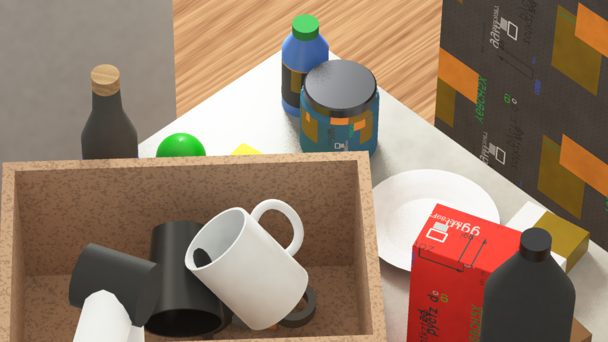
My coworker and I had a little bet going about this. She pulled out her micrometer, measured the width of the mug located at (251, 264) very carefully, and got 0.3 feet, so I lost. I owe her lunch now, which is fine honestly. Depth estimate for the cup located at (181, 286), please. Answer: 6.4 feet.
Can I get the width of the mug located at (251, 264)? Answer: 0.3 feet.
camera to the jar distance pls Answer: 7 feet.
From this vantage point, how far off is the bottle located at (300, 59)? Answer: 7.2 feet.
